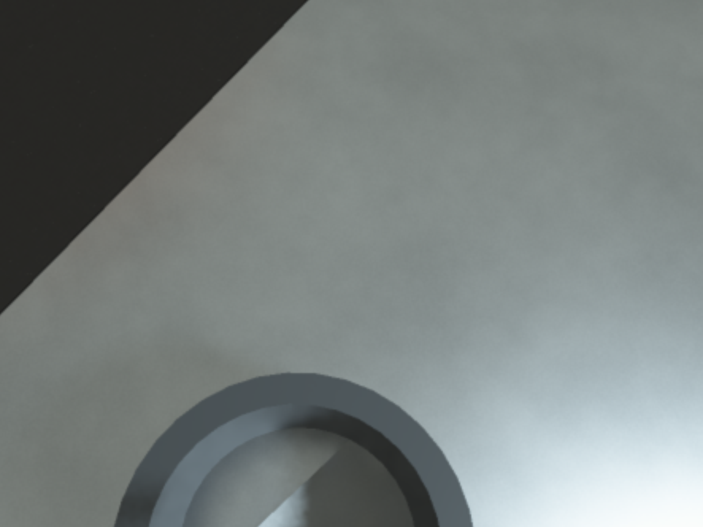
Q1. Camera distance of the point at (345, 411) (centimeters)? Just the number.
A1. 18.8

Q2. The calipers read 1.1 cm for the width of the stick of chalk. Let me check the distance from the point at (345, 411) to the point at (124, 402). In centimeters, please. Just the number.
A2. 8.8

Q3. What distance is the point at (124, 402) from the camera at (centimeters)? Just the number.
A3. 23.3

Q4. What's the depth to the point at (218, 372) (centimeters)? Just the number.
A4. 23.8

